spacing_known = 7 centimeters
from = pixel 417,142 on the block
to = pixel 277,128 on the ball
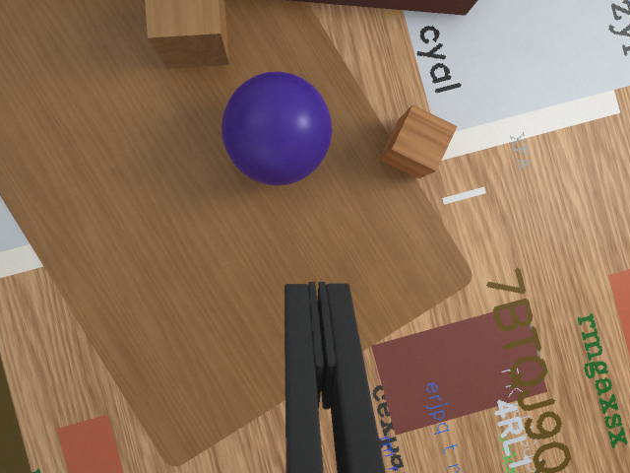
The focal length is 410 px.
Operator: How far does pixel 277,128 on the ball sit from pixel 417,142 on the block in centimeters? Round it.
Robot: 7 centimeters
